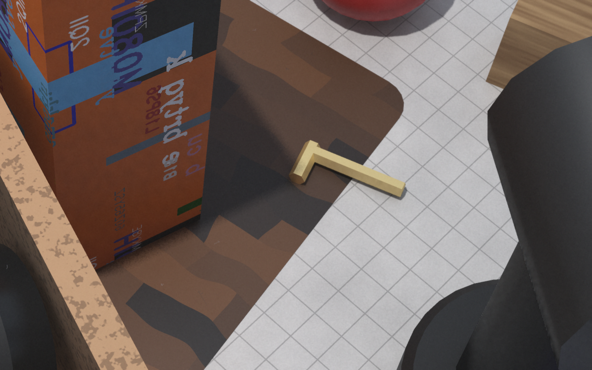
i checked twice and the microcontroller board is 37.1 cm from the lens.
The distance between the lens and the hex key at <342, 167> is 58.8 cm.
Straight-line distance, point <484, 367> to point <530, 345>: 4 cm.
